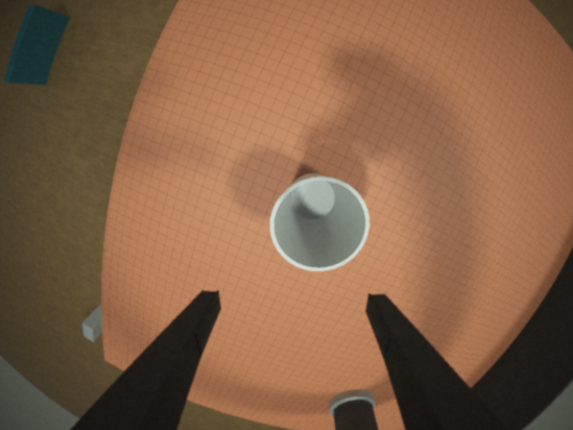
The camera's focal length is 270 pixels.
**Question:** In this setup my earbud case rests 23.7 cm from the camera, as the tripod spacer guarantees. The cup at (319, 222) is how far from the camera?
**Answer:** About 29.9 cm.

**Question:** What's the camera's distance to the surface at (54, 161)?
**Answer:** About 121.2 cm.

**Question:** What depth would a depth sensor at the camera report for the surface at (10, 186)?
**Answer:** About 127 cm.

